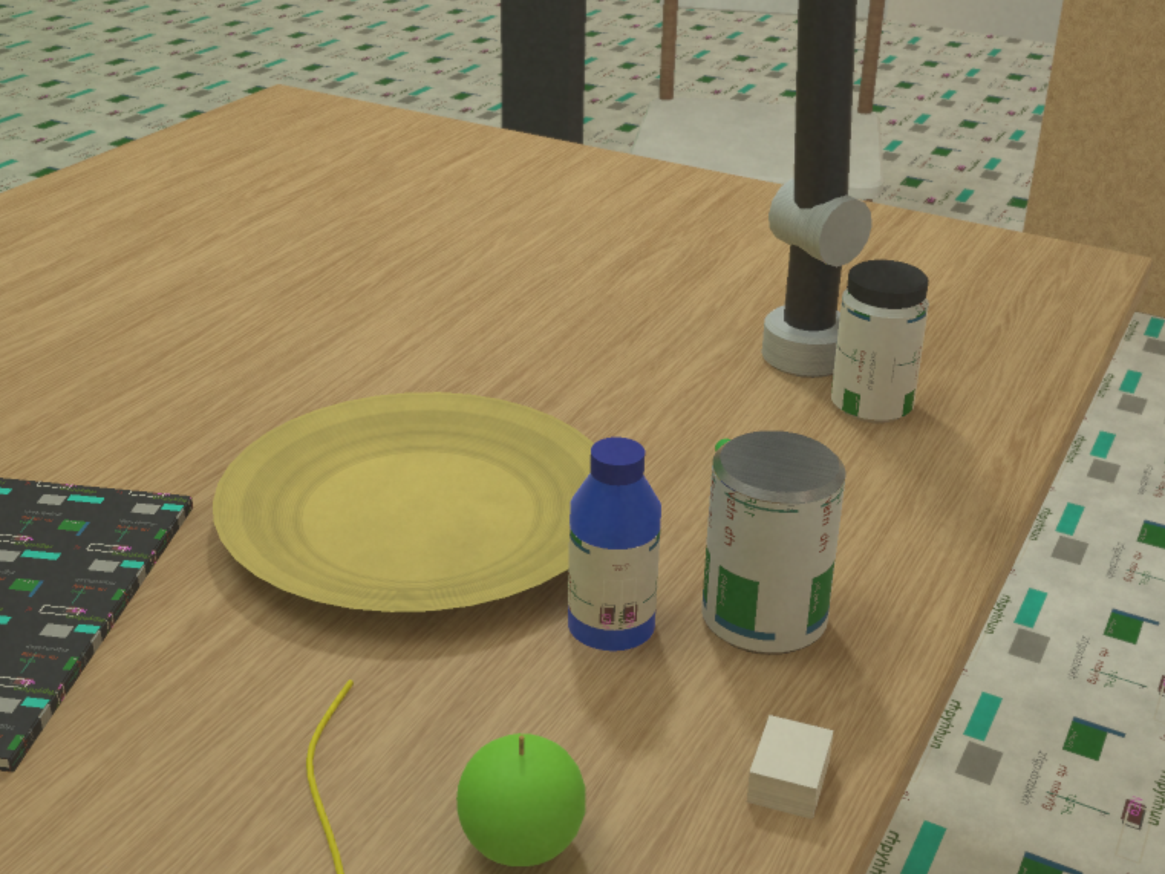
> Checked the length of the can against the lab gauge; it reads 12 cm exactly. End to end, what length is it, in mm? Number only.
120
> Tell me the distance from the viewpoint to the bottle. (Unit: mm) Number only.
768
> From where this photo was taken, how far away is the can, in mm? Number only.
760
